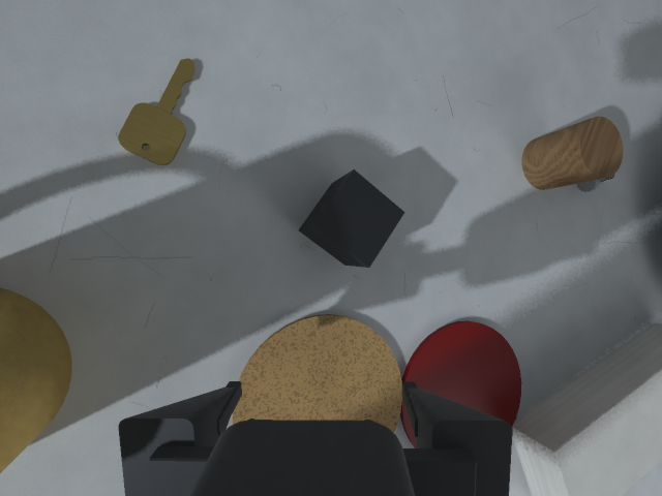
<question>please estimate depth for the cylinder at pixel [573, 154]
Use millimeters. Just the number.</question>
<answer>216</answer>
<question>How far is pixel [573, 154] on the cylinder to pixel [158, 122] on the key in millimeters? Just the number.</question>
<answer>249</answer>
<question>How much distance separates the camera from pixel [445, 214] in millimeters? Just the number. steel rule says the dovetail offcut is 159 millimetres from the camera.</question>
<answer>230</answer>
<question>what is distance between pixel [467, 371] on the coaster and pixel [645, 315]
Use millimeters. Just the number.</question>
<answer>197</answer>
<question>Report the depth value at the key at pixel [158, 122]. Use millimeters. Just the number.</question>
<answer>173</answer>
